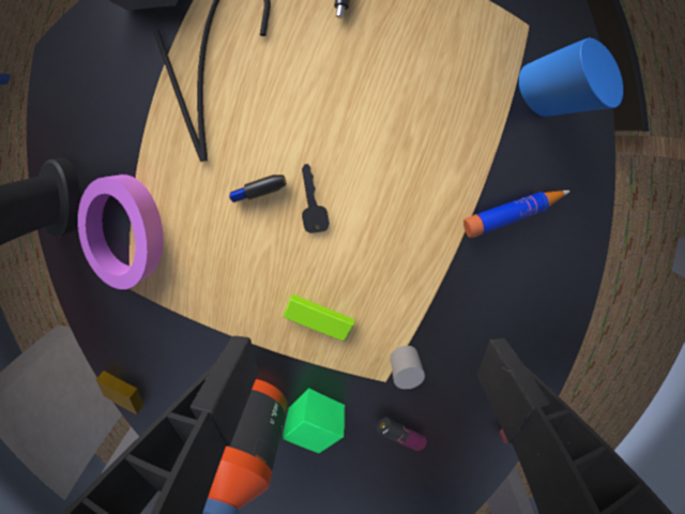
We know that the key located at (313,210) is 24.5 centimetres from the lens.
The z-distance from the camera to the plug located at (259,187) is 22.8 centimetres.
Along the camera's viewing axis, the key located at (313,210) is 24.5 centimetres out.
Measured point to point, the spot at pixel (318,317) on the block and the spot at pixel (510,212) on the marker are 21.9 centimetres apart.
